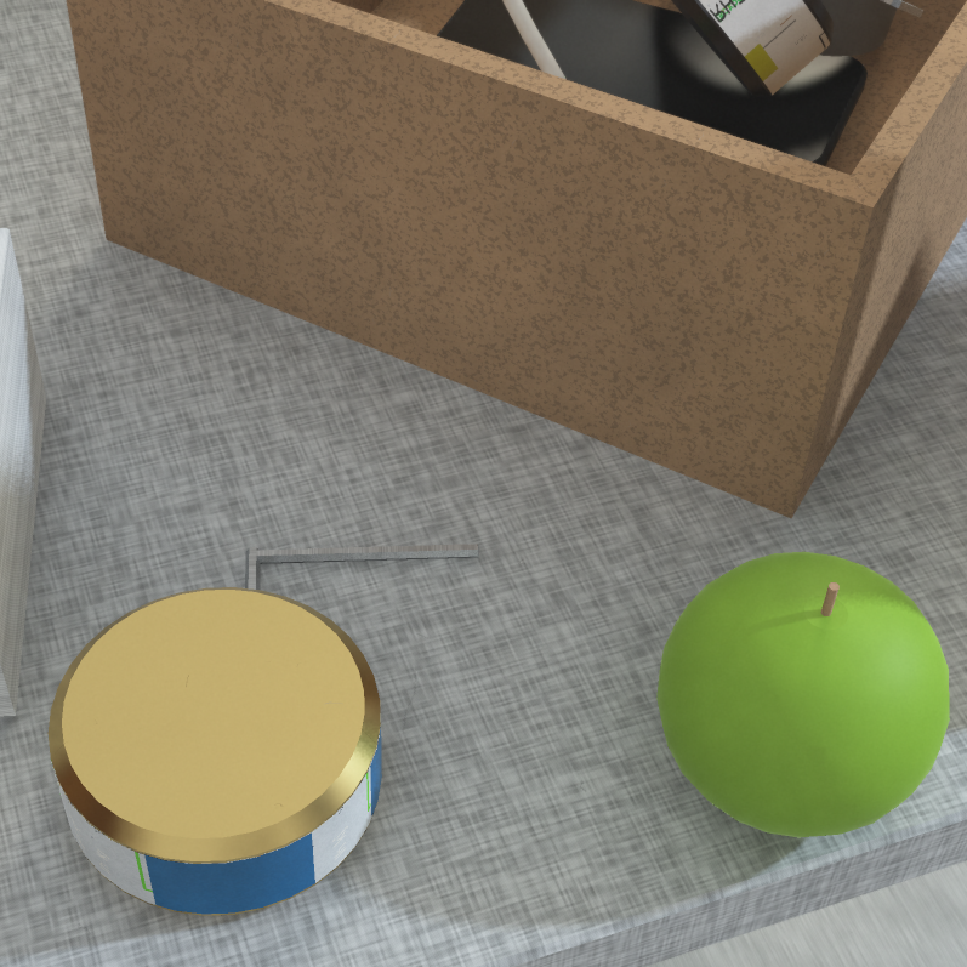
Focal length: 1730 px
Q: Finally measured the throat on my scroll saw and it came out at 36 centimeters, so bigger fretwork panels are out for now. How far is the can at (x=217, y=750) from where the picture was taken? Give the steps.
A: Physical size ≈ 8.3 cm
Edge pixels: (50, 755), (380, 747)
Size in pixels = √((380 - 50)² + (755 - 747)²) = 330 px
Depth = focal length × physical size / size in pixels = 1730 × 8.3 / 330 = 43.5 cm
